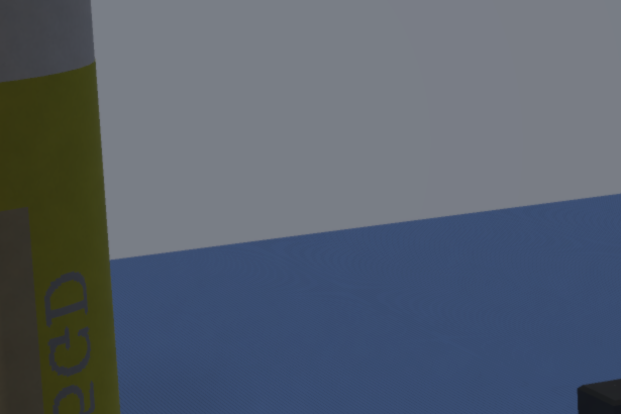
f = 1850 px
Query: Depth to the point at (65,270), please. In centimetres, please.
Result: 29.6 cm
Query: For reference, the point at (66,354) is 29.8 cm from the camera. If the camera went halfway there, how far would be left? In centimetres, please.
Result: 14.9 cm
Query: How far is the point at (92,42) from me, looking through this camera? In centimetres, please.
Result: 30.5 cm
